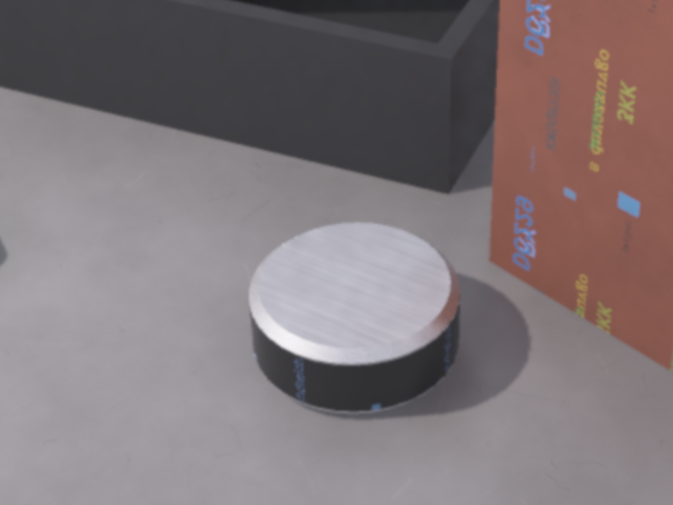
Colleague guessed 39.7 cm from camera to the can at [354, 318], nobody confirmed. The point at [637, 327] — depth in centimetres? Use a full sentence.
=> The distance from the camera to the point at [637, 327] is 60.7 cm.
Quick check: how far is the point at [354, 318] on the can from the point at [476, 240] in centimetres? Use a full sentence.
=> The straight-line distance between the point at [354, 318] on the can and the point at [476, 240] is 11 cm.
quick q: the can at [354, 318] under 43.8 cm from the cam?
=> no
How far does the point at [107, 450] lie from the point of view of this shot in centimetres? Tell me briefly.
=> The depth of the point at [107, 450] is 58.3 cm.
